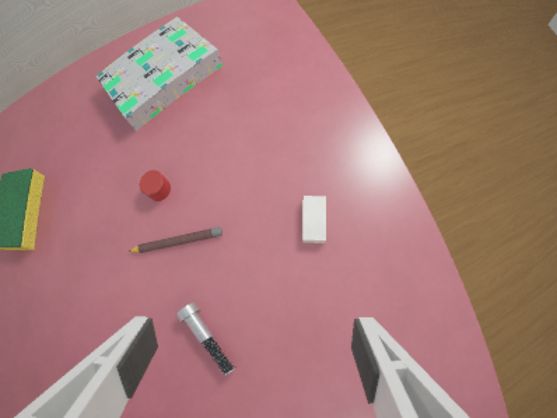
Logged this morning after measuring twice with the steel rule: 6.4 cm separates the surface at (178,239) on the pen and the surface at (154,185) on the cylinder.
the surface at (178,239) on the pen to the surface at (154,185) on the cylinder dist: 6.4 cm
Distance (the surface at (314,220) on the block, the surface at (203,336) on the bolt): 15.7 cm
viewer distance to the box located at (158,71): 37 cm
